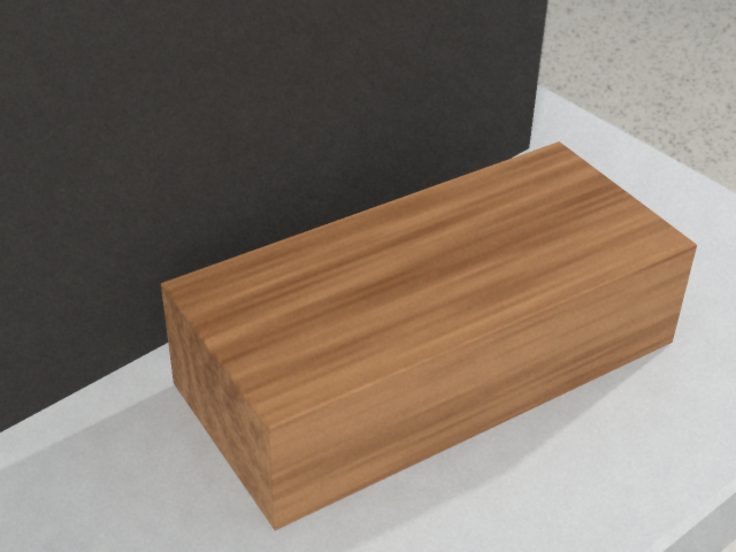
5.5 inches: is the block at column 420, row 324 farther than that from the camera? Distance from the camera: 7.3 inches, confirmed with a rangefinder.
yes
